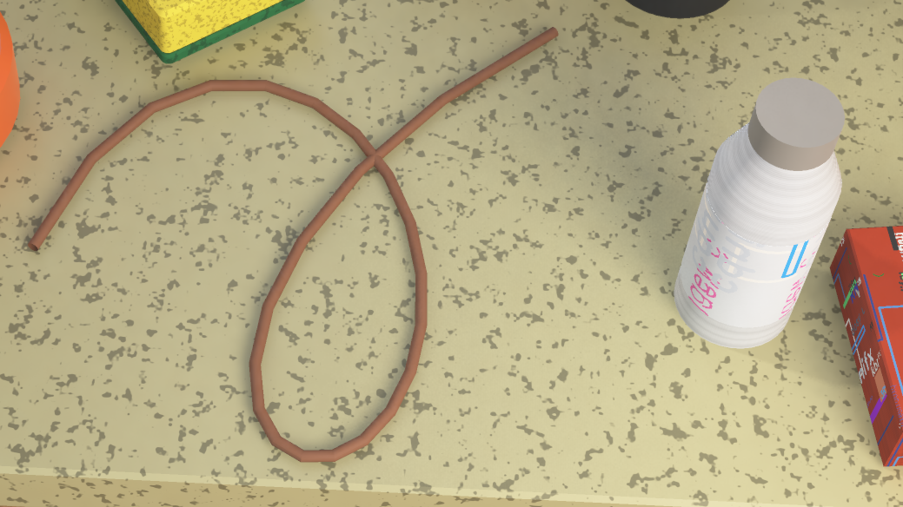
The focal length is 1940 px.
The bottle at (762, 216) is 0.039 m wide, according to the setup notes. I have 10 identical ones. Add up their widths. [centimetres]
39 centimetres
